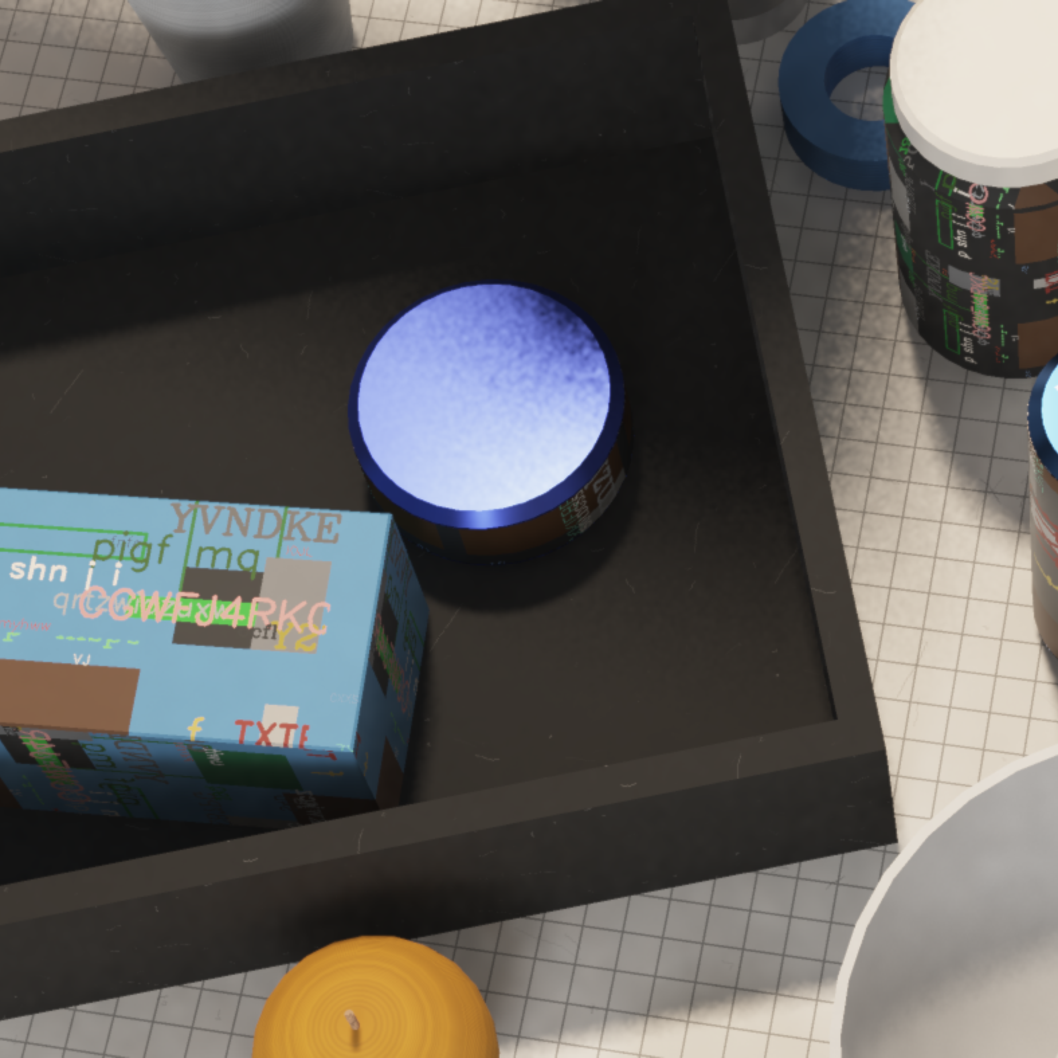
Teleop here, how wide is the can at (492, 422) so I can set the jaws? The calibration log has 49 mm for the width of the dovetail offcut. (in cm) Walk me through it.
Depth: about 113.5 cm
Edge pixels: (358, 460), (624, 384)
Apparent size = sqrt((624 - 358)^2 + (460 - 384)^2) = 277 px
Focal length: about 3750 px
True size = depth * apparent size / focal length = 113.5 * 277 / 3750 = 8.4 cm
